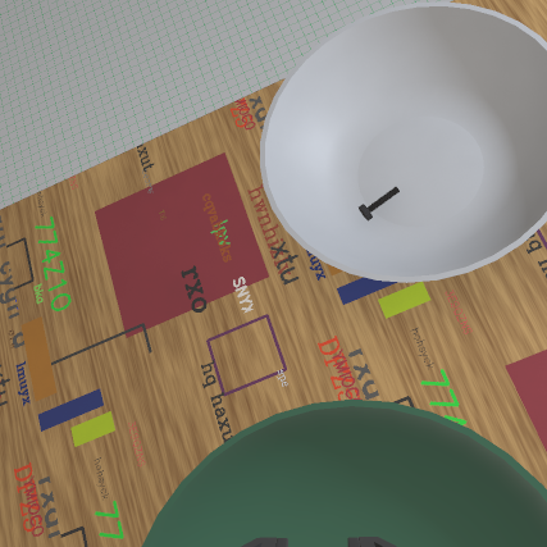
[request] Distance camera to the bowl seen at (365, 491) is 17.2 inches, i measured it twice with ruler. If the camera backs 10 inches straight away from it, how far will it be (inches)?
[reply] 27.2
